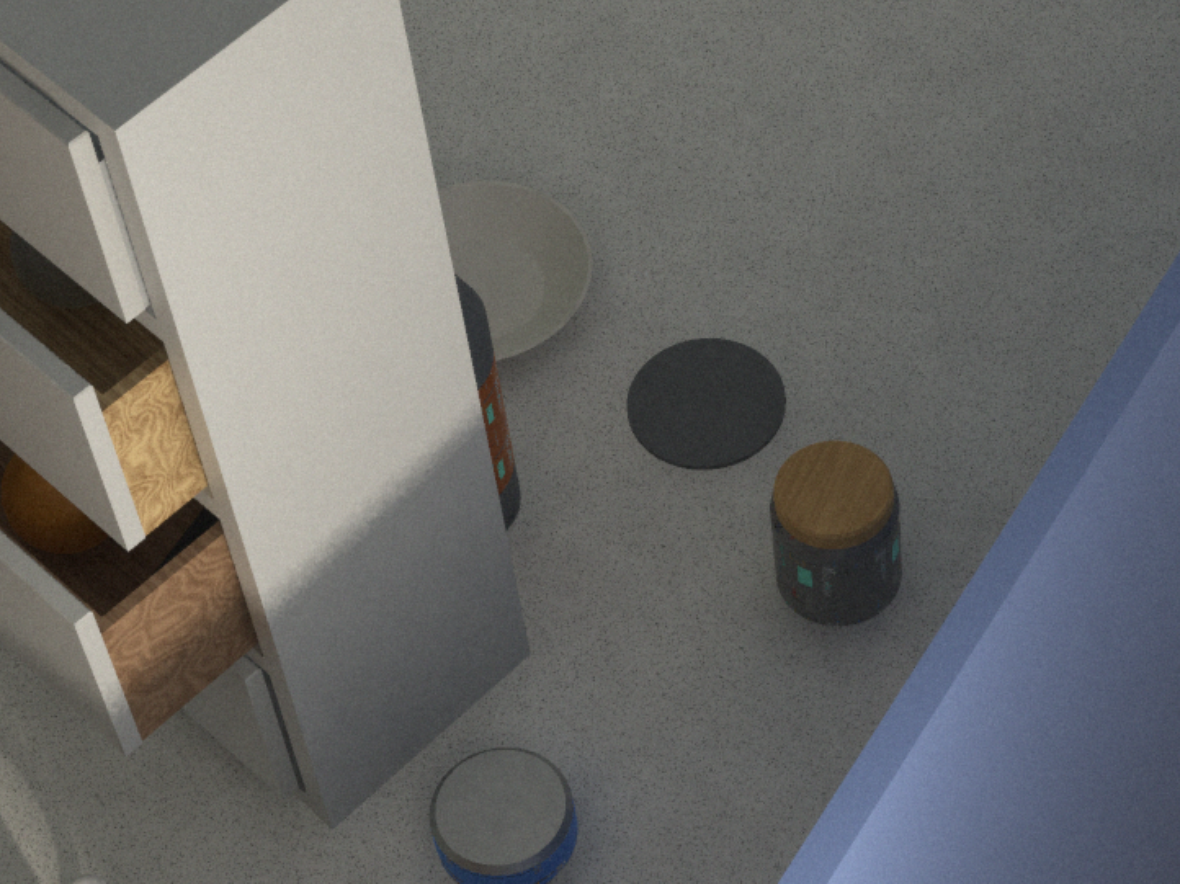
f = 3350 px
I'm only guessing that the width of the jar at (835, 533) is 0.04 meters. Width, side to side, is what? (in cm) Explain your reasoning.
Distance from the camera ≈ 200.4 cm
Edges: (772, 535), (900, 531)
Size in the image = √((900 − 772)² + (535 − 531)²) = 128 px
Actual size = distance from the camera × size in the image / focal length = 200.4 × 128 / 3350 = 7.7 cm
